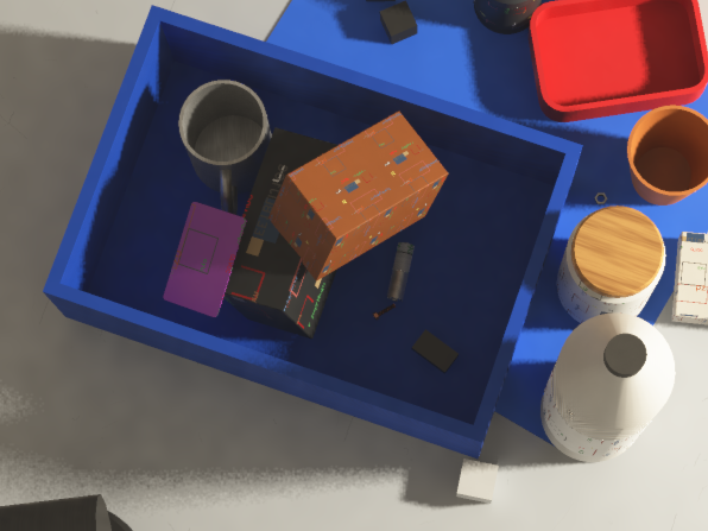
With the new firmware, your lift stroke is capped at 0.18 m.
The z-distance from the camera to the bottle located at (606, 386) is 1.6 m.
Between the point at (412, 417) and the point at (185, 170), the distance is 0.33 m.
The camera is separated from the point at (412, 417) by 1.75 m.
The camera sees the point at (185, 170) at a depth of 1.92 m.
